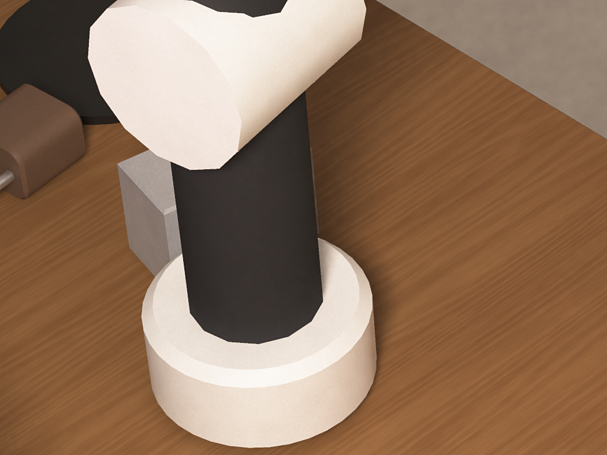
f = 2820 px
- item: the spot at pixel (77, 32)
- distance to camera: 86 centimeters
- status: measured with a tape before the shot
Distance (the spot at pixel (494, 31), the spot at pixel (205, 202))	138.3 centimeters.
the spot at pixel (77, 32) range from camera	86 centimeters.
